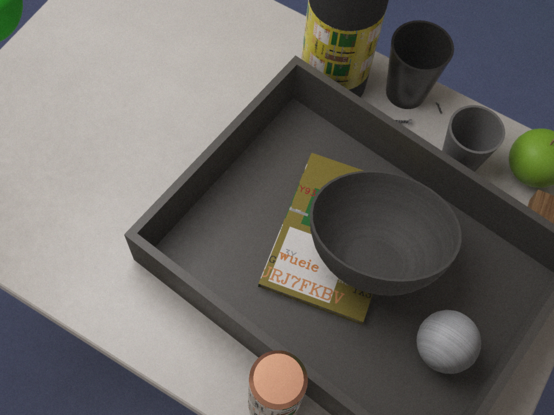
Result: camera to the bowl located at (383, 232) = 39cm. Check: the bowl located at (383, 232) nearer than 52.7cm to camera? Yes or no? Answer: yes
